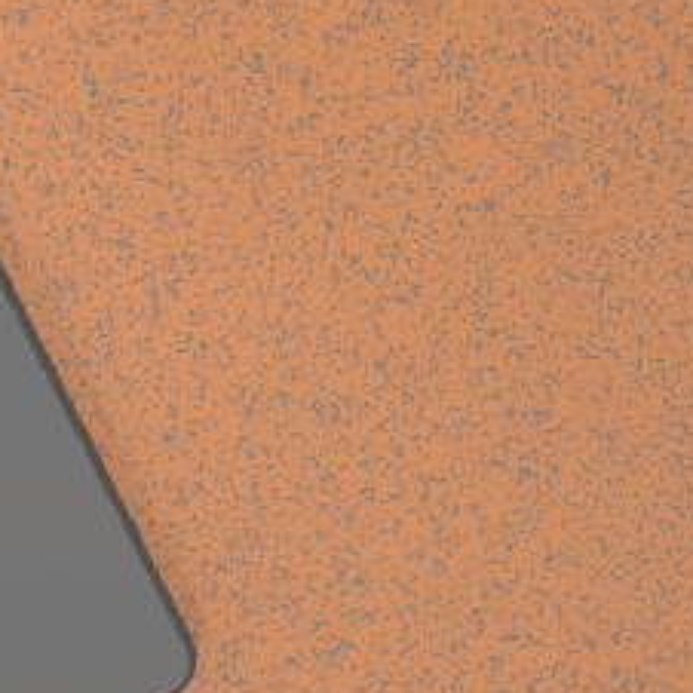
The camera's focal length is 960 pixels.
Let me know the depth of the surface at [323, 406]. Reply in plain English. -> The z-distance from the camera to the surface at [323, 406] is 9.7 inches.
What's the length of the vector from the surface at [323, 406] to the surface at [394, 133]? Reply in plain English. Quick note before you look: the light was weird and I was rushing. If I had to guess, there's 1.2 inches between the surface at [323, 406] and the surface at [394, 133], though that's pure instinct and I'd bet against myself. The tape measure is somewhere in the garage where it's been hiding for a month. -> Straight-line distance, the surface at [323, 406] to the surface at [394, 133]: 2.7 inches.
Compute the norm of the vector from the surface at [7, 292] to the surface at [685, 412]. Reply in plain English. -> The straight-line distance between the surface at [7, 292] and the surface at [685, 412] is 6.9 inches.
